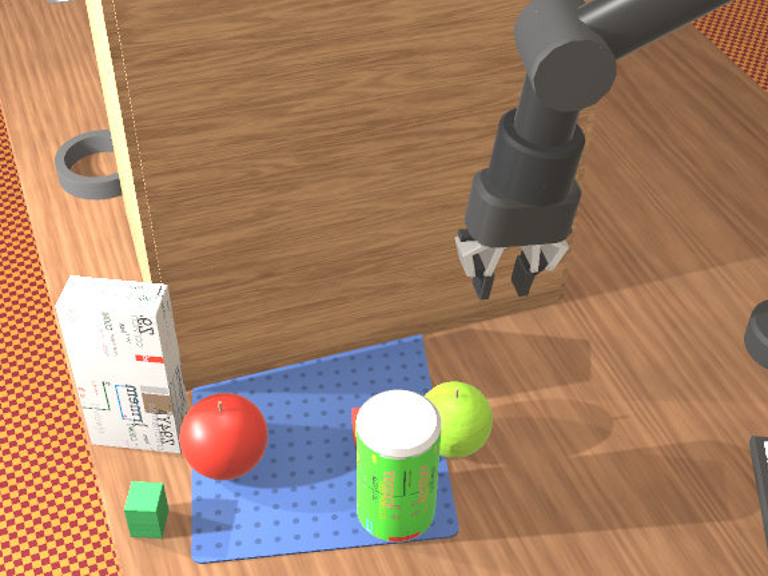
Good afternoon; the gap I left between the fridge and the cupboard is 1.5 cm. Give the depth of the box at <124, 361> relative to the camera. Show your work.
Physical span ≈ 8.6 cm
Edge pixels: (73, 372), (178, 355)
Span in pixels = √((178 - 73)² + (372 - 355)²) = 106 px
Focal length ≈ 1130 px
Distance = focal length × physical span / span in pixels = 1130 × 8.6 / 106 = 91.7 cm
